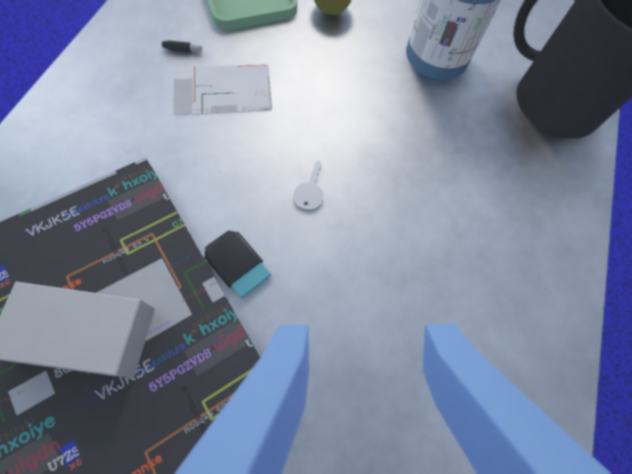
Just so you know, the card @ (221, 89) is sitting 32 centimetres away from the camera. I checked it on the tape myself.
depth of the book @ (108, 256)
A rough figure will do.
26 centimetres

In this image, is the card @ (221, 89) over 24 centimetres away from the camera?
yes

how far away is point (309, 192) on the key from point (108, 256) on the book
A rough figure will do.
14 centimetres

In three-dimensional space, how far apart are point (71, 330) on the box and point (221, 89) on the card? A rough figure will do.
20 centimetres

